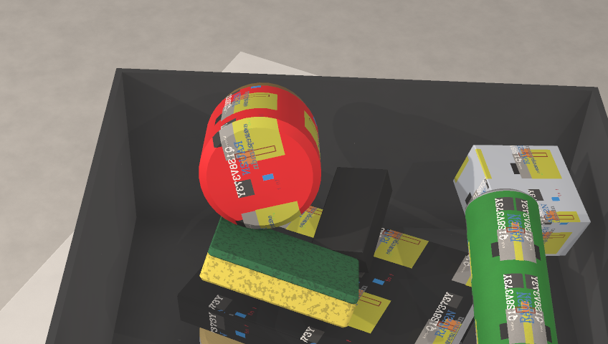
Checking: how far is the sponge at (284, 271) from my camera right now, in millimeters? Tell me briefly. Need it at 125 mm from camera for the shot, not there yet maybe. 709 mm from the camera.
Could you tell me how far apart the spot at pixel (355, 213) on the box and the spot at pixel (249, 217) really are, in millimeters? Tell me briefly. roughly 93 mm
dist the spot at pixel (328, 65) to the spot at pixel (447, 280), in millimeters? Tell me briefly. Around 1714 mm, point to point.
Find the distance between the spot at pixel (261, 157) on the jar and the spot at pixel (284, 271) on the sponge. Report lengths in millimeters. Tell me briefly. 84 mm
